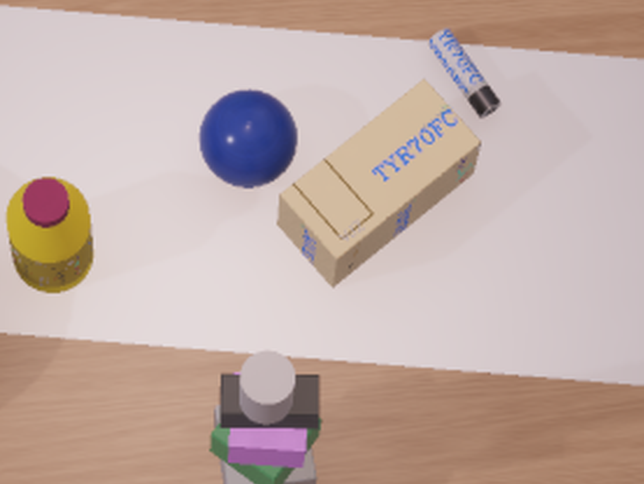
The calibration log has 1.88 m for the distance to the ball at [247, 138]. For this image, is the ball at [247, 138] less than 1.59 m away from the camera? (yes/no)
No
